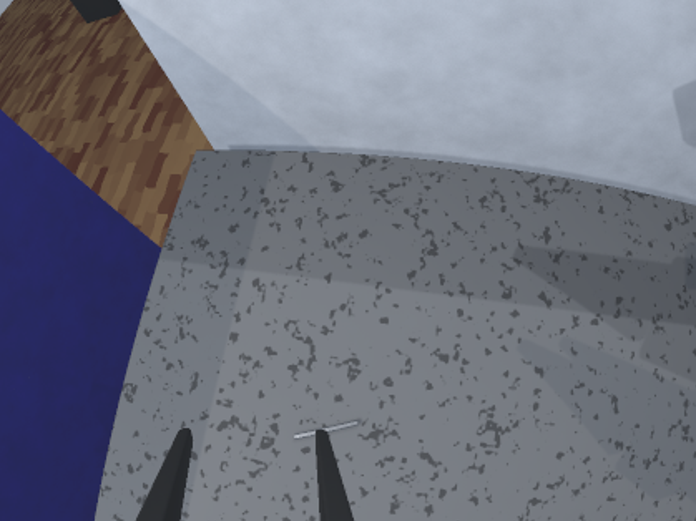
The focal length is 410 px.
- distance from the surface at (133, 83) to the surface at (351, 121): 1943mm
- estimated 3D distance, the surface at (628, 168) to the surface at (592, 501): 310mm
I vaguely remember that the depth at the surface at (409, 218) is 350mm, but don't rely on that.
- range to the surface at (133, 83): 1785mm
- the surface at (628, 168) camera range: 353mm
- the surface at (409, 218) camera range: 338mm
